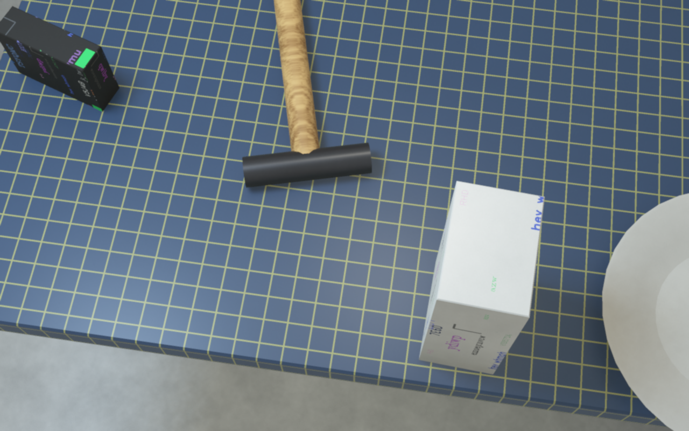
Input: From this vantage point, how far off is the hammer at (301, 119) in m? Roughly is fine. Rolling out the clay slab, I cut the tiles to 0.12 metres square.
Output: 0.79 metres, roughly.
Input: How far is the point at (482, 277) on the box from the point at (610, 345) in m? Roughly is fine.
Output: That's roughly 0.18 metres.
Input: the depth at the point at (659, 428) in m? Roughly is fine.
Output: 1.38 metres from the camera.
